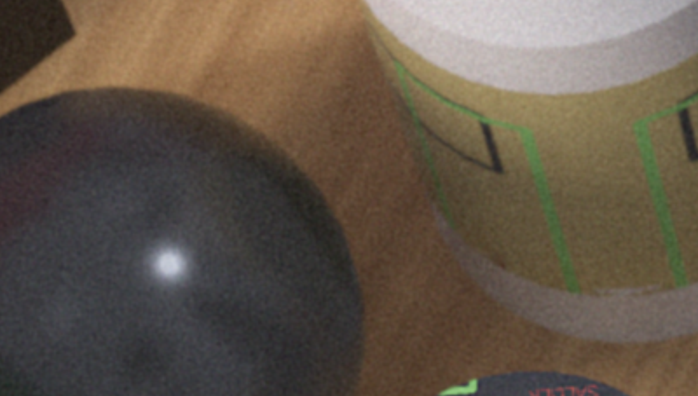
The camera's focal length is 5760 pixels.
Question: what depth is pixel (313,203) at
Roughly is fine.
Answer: ~30in.

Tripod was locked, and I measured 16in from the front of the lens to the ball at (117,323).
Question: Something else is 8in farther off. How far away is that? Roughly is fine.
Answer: 24in.

